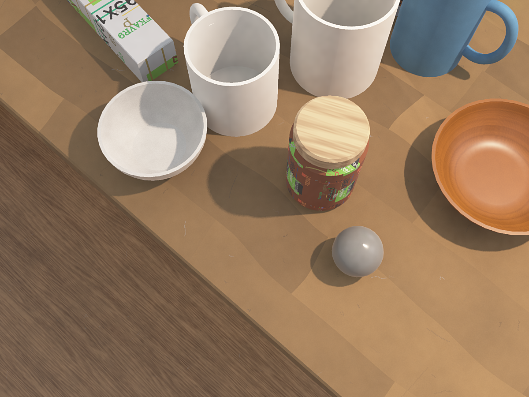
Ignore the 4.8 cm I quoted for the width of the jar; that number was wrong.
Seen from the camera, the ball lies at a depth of 45.3 cm.
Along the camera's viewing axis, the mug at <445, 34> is 50.4 cm out.
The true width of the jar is 6 cm.
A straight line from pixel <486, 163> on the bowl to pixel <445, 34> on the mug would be 12.4 cm long.
